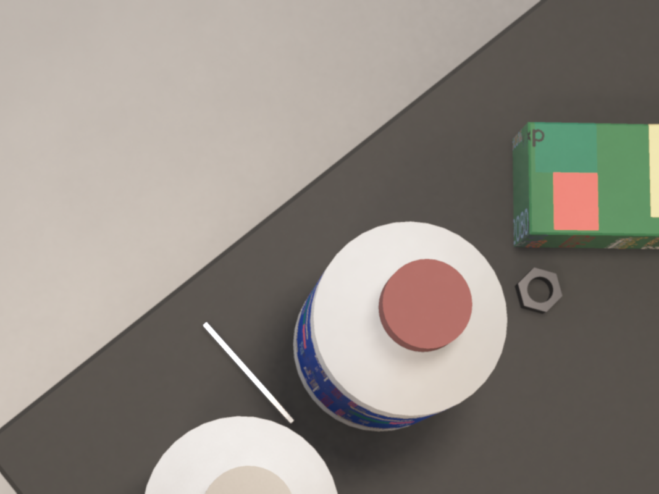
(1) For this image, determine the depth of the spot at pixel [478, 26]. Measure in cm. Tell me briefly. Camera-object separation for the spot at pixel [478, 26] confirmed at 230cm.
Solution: The depth at the spot at pixel [478, 26] is 230 centimeters.
